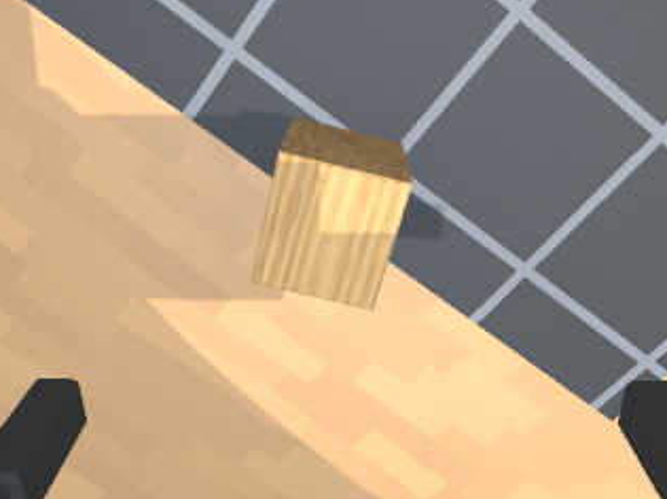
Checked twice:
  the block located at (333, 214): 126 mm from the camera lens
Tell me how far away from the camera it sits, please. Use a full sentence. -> The block located at (333, 214) sits 126 mm from the camera.
